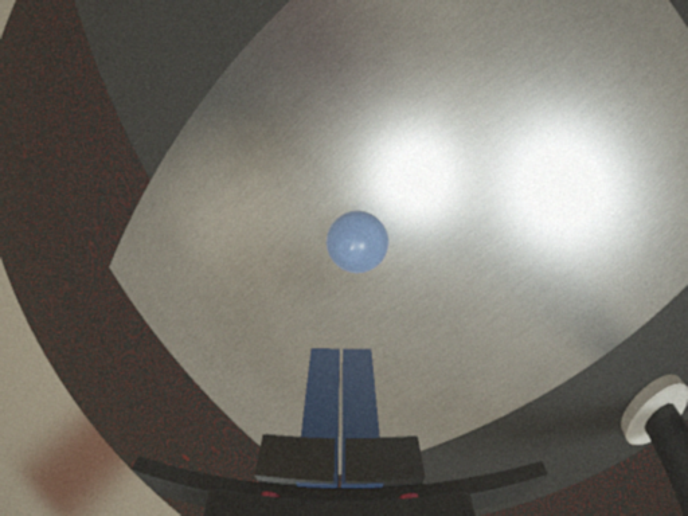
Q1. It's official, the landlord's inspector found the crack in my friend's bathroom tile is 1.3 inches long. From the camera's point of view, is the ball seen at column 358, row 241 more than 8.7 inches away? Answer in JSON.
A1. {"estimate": false}

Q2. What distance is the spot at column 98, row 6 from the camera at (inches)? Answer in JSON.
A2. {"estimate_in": 9}

